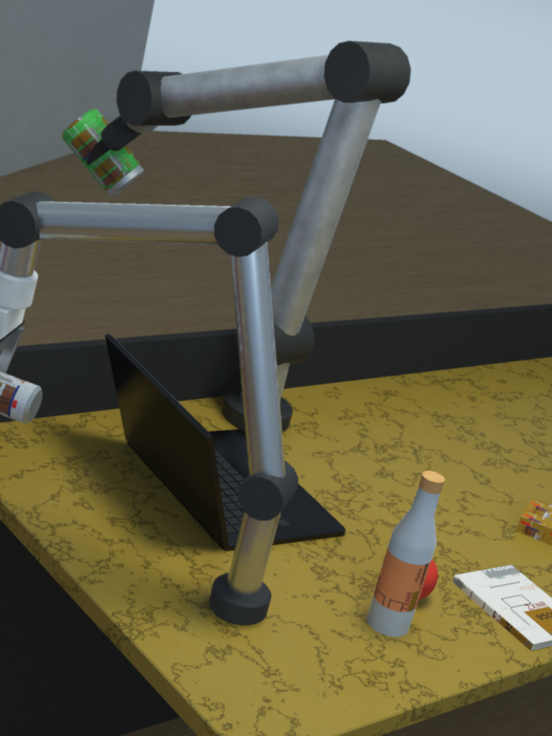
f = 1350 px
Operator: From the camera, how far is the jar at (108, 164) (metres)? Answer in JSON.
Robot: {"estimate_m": 2.48}
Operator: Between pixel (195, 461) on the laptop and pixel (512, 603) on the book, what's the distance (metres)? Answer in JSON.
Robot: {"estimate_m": 0.5}
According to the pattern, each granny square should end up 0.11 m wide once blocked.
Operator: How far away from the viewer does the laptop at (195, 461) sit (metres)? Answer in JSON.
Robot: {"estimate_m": 1.87}
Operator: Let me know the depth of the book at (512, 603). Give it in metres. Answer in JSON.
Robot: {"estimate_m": 1.94}
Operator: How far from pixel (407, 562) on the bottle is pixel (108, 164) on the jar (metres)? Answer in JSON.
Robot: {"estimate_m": 1.07}
